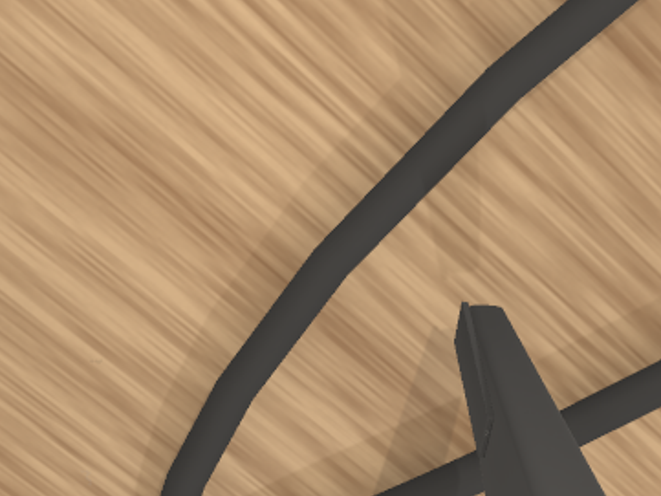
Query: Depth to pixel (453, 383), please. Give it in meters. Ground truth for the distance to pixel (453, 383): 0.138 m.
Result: It's 0.138 m away.
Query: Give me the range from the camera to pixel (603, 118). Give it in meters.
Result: It's 0.127 m away.
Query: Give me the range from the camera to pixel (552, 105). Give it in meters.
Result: 0.125 m from the camera.
